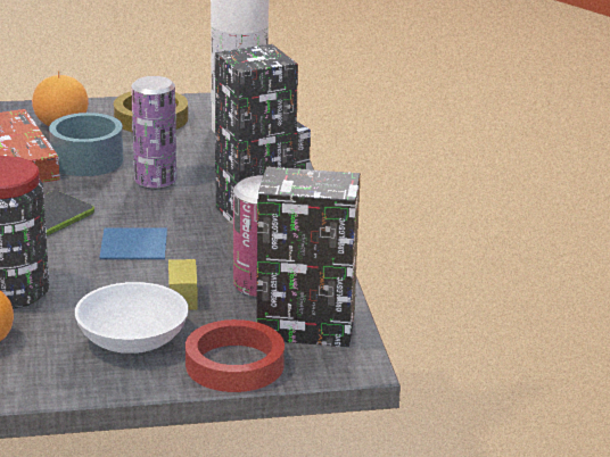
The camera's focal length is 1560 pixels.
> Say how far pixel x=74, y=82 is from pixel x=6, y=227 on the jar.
0.5 m.
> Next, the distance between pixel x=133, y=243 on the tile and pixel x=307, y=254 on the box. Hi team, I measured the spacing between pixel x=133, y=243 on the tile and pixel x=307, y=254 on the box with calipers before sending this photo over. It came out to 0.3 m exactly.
0.3 m.
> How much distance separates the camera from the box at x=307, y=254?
1.5 m.
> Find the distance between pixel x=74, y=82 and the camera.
2 m.
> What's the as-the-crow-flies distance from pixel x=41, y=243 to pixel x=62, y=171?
0.3 m.
